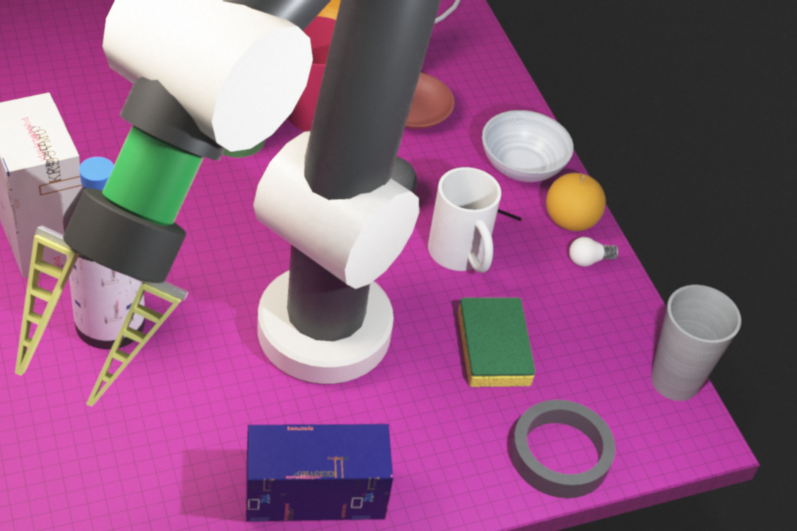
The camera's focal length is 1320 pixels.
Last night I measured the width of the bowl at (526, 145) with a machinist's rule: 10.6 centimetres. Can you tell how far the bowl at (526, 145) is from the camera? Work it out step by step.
Real size ≈ 10.6 cm (given)
Edges: (483, 146), (573, 146)
Size in the image = 573 − 483 = 90 px
Depth = focal length × real size / size in the image = 1320 × 10.6 / 90 = 155.5 cm
